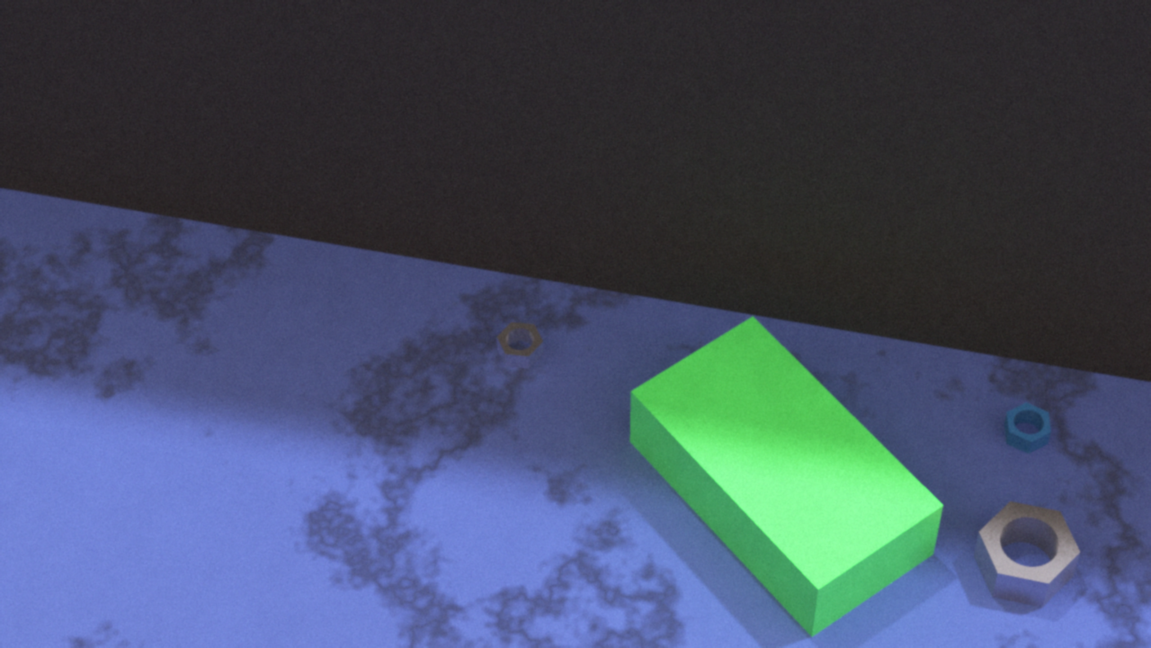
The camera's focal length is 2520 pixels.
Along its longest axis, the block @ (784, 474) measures 6.8 cm.
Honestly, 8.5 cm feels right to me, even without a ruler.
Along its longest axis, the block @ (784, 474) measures 6.8 cm.
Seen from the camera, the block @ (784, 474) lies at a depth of 55 cm.
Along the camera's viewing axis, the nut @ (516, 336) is 59.6 cm out.
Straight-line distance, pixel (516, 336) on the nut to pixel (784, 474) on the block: 8.1 cm.
